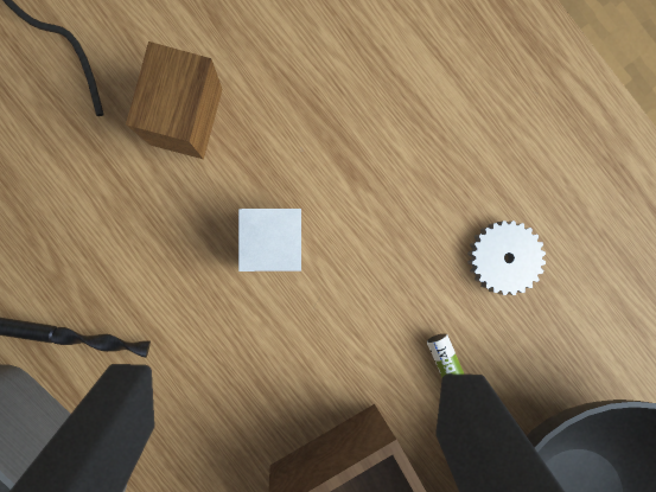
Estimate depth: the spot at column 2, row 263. About 30 centimetres.
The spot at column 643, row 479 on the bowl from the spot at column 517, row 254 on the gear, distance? About 17.2 centimetres.
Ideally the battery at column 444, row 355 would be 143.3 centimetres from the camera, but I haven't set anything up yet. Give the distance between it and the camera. About 31.4 centimetres.
